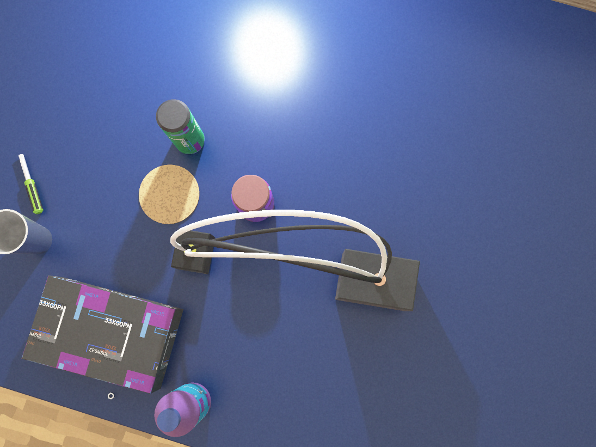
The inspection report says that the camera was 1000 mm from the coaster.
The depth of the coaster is 1000 mm.
